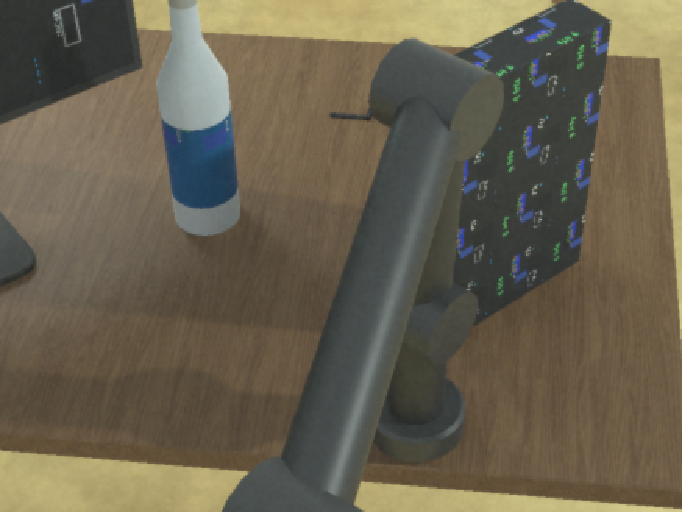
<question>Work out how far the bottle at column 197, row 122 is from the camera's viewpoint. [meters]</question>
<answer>1.42</answer>
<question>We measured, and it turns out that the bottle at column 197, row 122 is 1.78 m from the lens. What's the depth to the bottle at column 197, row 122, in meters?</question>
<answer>1.78</answer>
